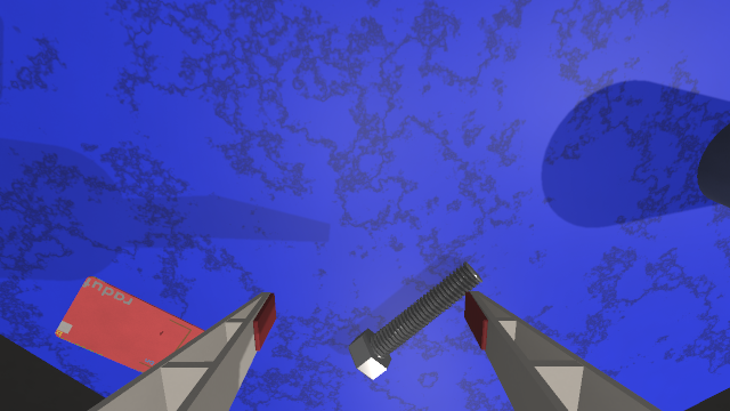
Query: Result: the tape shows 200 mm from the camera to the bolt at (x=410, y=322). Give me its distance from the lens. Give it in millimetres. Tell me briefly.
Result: The depth is 200 millimeters.
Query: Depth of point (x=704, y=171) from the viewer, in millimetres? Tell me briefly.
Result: That's 194 millimeters.
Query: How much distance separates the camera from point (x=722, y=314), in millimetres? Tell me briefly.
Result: That's 243 millimeters.
